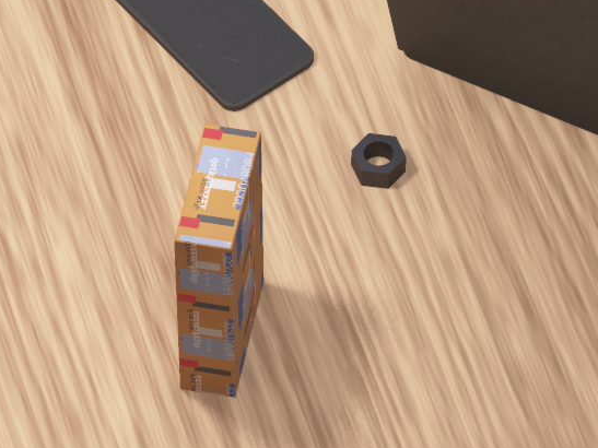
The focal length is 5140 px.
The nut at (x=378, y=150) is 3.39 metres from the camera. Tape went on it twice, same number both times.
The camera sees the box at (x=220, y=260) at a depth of 3.16 metres.
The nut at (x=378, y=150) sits 3.39 metres from the camera.
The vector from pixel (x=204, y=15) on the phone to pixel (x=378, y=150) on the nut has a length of 0.16 metres.
